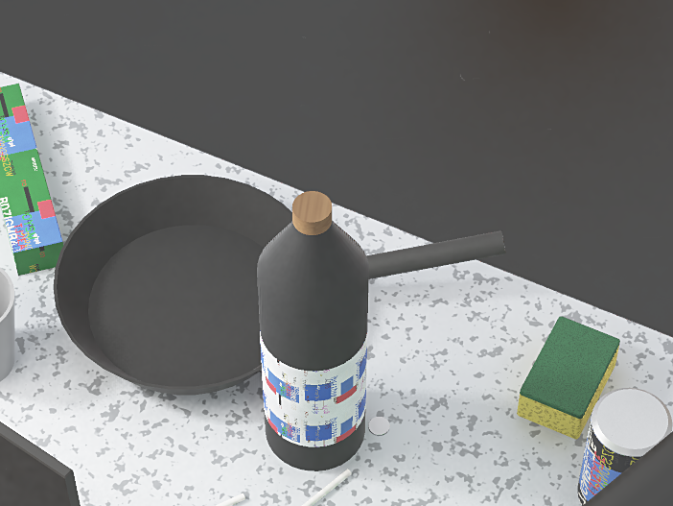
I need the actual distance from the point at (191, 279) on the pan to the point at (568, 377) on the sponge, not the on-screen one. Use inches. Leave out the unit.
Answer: 14.3
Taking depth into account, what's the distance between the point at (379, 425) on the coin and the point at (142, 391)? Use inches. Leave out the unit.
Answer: 8.4
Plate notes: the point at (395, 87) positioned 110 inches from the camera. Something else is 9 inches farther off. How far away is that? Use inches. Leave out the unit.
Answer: 119
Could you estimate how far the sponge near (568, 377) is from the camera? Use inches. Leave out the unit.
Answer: 67.9
